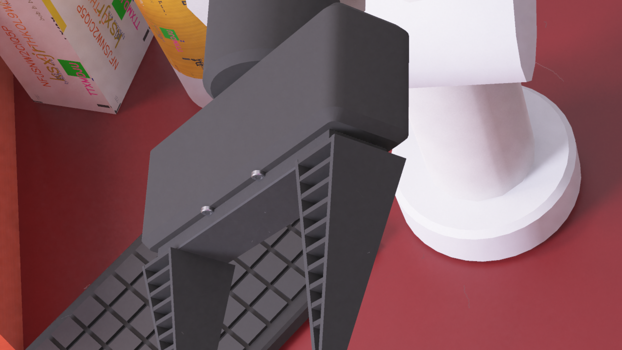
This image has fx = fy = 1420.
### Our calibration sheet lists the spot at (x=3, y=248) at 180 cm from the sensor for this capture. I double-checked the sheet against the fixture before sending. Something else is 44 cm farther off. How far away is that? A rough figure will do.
That would be 224 cm.

